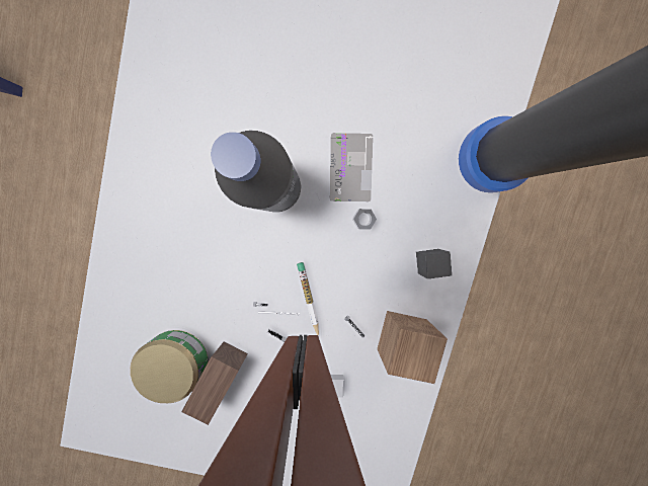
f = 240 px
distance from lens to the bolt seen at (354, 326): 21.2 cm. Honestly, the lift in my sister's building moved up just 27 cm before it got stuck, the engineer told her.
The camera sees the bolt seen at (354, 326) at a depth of 21.2 cm.
